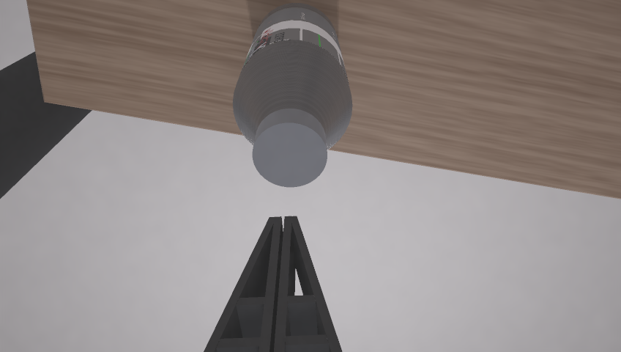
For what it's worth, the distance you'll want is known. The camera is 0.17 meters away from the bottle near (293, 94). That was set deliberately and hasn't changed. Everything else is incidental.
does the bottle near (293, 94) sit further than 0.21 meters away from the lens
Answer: nope
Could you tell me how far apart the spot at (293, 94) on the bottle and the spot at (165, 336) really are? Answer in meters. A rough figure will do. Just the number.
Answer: 1.86
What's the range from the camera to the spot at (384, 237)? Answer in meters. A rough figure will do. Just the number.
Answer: 1.46
